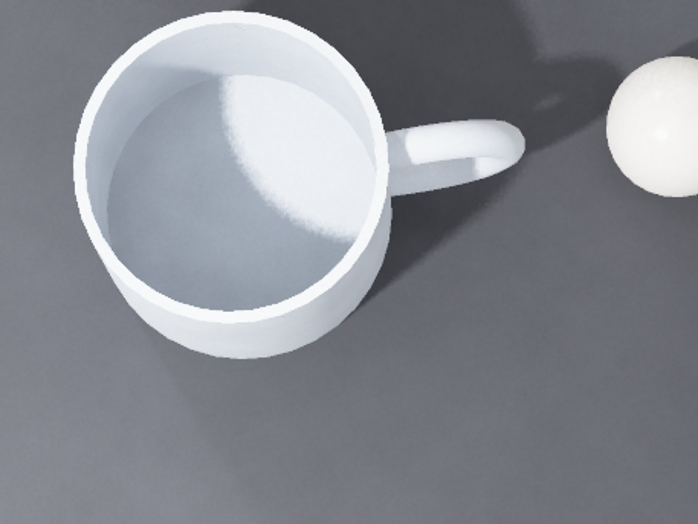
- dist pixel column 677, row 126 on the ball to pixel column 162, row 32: 143 millimetres
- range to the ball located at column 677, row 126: 1212 millimetres
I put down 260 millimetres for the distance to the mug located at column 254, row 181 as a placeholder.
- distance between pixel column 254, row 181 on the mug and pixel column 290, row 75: 32 millimetres
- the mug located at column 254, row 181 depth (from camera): 1246 millimetres
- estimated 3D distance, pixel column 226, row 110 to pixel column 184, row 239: 38 millimetres
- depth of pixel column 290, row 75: 1237 millimetres
